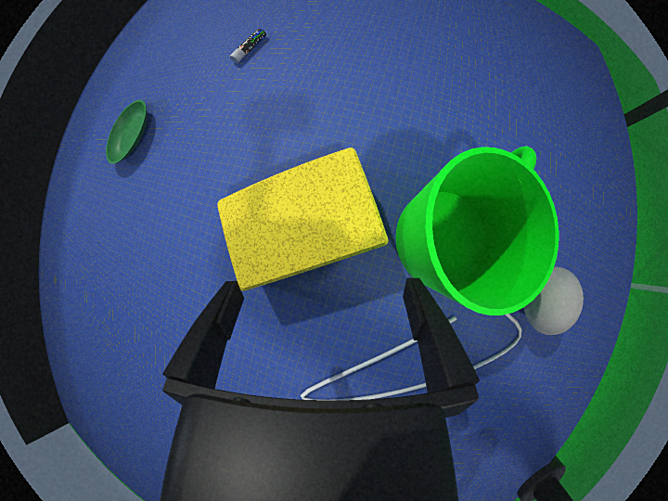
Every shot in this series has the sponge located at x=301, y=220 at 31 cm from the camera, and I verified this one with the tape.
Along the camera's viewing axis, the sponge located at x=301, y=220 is 31 cm out.
